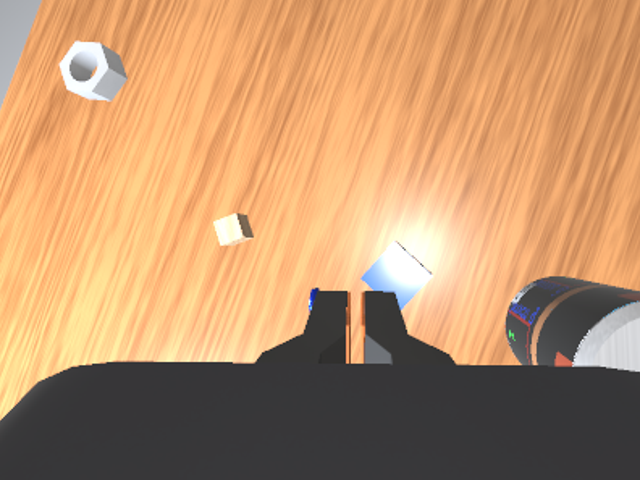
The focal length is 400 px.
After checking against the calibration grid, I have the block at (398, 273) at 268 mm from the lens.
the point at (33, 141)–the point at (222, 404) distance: 416 mm.
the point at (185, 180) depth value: 349 mm.
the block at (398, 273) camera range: 268 mm.
